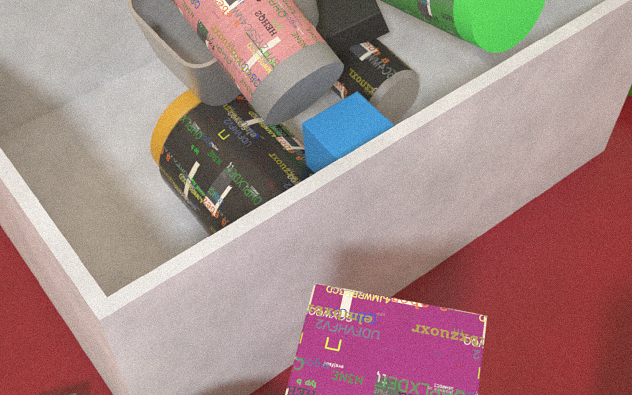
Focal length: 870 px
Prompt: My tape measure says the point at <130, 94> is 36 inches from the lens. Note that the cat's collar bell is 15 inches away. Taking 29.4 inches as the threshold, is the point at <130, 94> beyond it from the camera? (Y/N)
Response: Y

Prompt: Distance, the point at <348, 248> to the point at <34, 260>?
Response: ~9.9 inches

